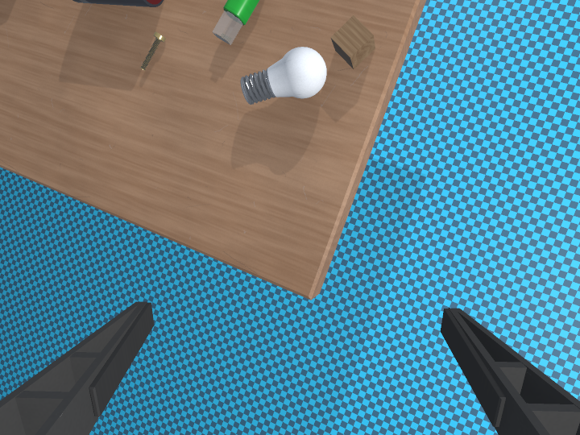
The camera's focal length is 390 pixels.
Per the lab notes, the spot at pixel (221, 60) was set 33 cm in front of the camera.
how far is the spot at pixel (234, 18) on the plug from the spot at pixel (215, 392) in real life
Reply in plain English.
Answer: 135 cm
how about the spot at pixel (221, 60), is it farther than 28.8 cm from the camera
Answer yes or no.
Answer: yes
